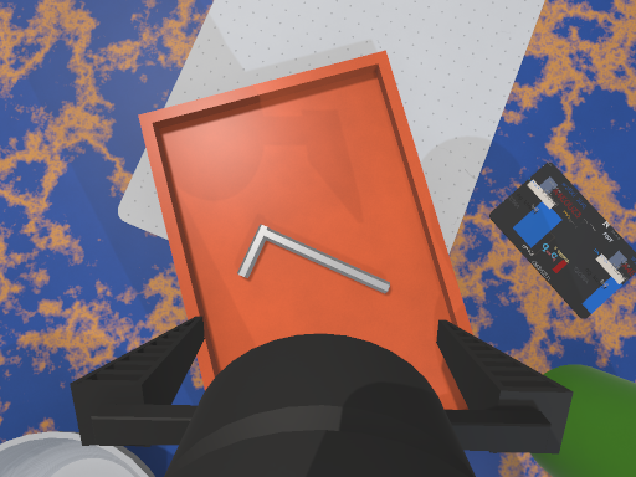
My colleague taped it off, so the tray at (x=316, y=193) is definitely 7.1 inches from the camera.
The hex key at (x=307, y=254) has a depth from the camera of 6.8 inches.
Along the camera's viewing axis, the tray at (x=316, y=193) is 7.1 inches out.
